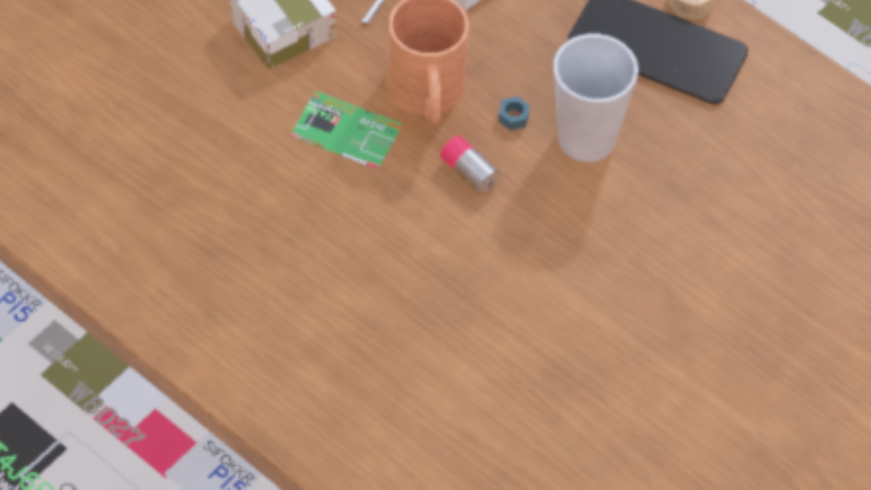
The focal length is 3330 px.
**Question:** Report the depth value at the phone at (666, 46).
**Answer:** 3 m

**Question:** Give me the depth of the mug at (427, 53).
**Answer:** 2.9 m

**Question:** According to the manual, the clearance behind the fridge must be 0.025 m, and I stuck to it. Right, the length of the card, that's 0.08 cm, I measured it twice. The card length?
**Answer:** Roughly 0.08 m. The 0.08 cm figure must have the wrong number or unit.

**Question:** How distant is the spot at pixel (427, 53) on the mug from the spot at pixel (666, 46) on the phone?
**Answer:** 0.24 m

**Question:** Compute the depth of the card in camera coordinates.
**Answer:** 2.96 m

